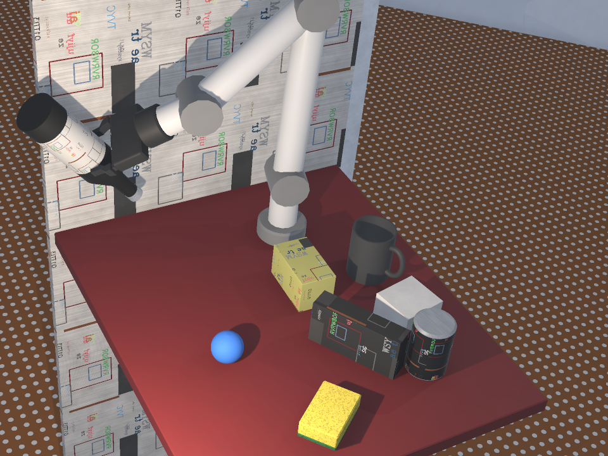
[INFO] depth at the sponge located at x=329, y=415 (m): 1.71
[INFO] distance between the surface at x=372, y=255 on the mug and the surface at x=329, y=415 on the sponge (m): 0.37
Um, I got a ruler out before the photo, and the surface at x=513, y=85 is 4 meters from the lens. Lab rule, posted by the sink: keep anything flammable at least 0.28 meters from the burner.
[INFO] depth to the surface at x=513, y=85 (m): 4
